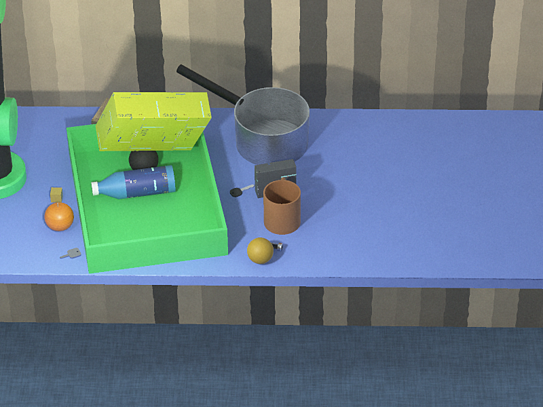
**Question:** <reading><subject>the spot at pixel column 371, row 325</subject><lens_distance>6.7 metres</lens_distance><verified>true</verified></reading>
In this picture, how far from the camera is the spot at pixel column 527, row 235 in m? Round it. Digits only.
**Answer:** 5.3

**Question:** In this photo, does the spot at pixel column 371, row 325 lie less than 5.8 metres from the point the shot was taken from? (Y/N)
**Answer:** N.

